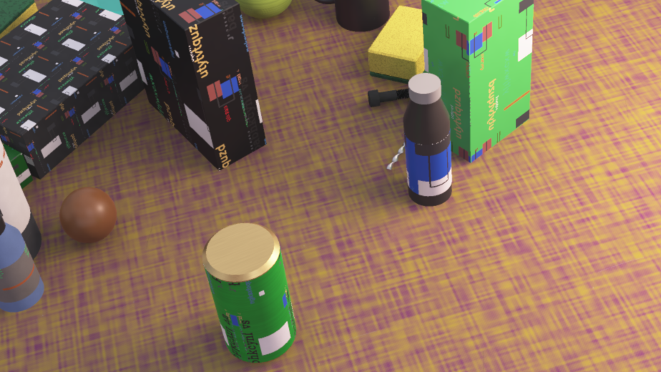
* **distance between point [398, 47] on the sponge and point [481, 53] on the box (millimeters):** 192
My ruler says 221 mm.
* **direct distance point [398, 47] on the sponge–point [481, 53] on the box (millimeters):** 221
